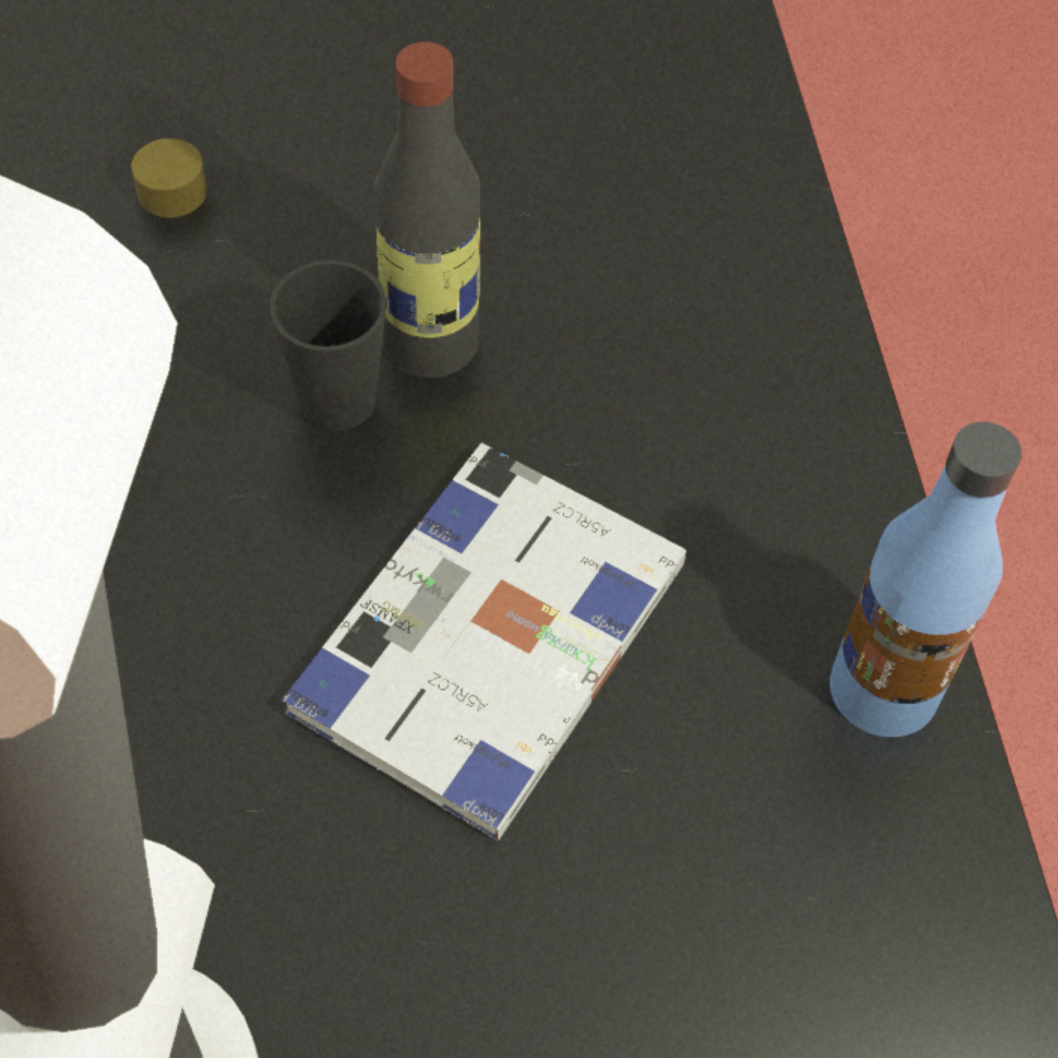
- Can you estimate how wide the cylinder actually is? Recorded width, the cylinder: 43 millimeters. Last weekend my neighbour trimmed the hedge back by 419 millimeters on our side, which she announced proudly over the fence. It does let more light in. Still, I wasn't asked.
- 43 millimeters
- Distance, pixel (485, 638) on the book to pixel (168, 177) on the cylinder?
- 387 millimeters
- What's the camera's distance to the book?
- 975 millimeters
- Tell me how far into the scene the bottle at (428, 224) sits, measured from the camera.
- 976 millimeters
